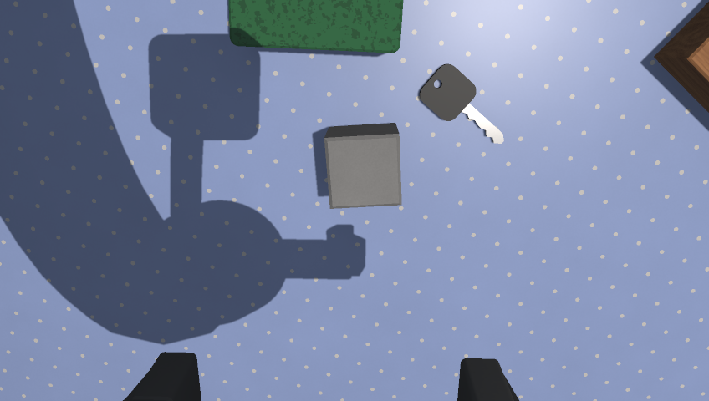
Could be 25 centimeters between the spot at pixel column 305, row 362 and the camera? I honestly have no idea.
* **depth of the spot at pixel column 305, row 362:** 30 centimeters
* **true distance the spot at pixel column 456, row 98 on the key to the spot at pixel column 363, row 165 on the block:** 6 centimeters
